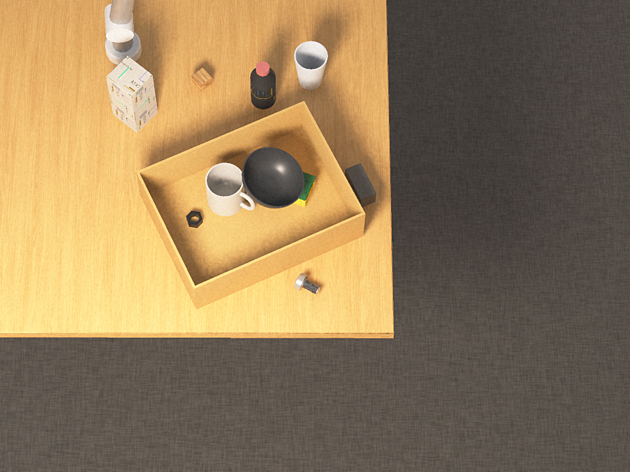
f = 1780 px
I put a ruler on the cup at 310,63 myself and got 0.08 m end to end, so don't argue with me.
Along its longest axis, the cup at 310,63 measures 0.08 m.
